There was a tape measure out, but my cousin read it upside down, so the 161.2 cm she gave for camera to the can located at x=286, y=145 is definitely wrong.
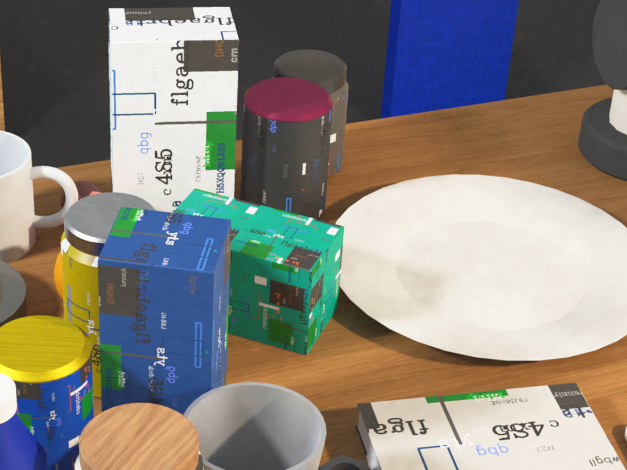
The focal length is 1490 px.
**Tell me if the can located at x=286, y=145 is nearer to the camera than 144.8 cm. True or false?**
true

